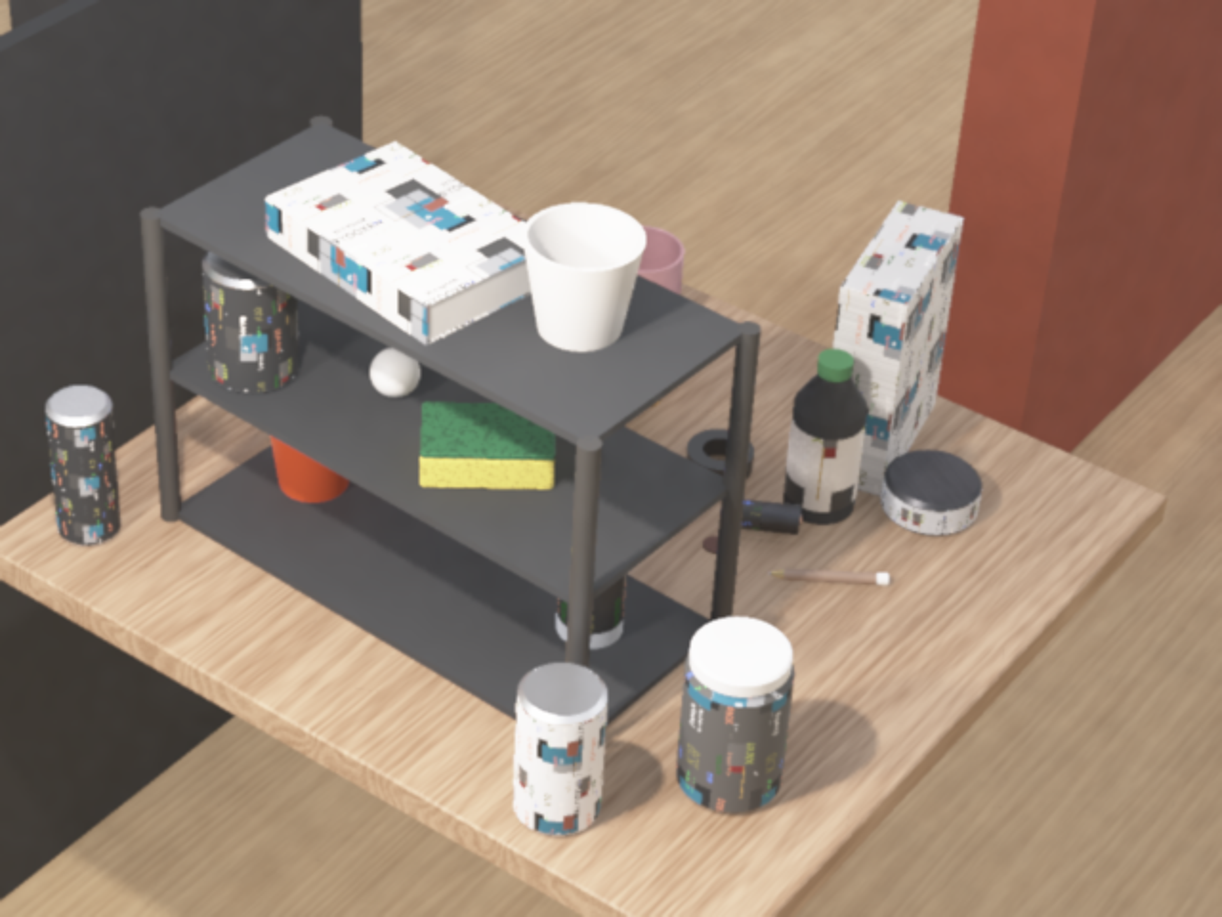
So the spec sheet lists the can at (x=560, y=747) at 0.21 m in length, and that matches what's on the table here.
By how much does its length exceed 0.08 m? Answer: 0.13 m.
